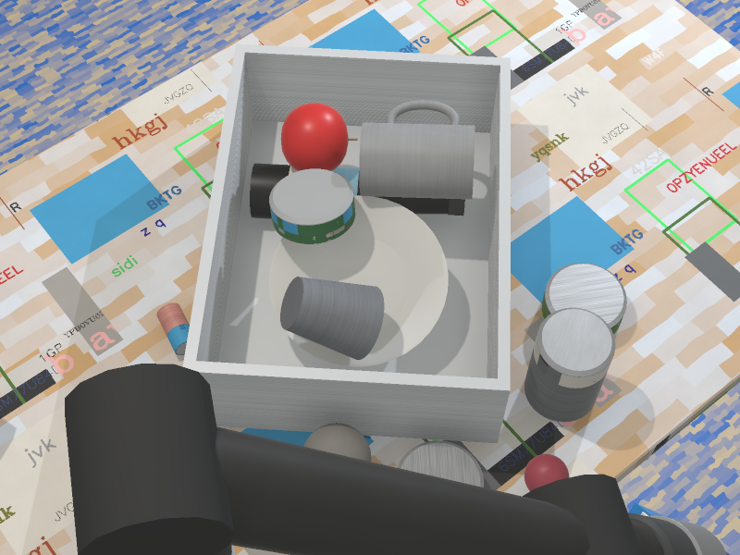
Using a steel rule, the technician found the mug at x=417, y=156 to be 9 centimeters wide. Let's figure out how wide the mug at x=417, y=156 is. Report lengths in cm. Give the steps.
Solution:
Actual span ≈ 9.0 cm (as stated)
So the width is 9.0 cm.
